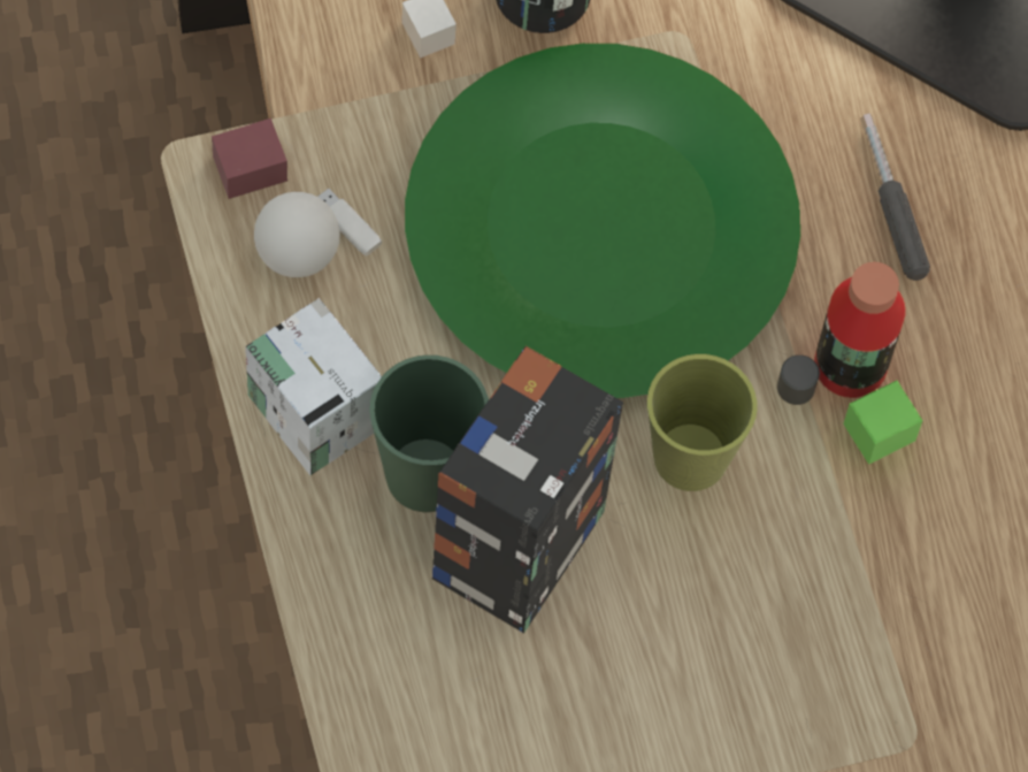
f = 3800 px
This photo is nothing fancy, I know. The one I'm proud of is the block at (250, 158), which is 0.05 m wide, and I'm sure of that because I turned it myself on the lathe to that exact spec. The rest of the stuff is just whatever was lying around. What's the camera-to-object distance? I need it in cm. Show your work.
Actual size ≈ 5.0 cm, as given
Edge pixels: (218, 168), (282, 148)
Apparent size = √((282 − 218)² + (168 − 148)²) = 67 px
Depth = focal length × actual size / apparent size = 3800 × 5.0 / 67 = 283.6 cm
